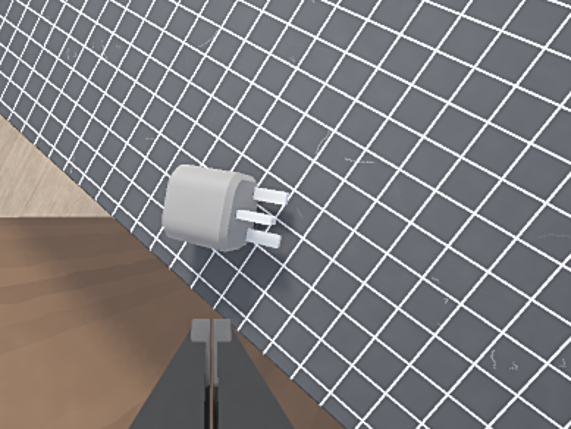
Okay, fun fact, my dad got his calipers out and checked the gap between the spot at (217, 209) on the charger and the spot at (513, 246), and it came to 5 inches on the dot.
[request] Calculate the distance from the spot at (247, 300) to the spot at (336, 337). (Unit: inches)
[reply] 1.9
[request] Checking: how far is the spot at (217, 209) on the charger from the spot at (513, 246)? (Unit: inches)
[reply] 5
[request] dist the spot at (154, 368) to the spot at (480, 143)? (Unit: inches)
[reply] 22
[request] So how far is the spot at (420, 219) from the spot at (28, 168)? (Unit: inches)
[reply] 49.3
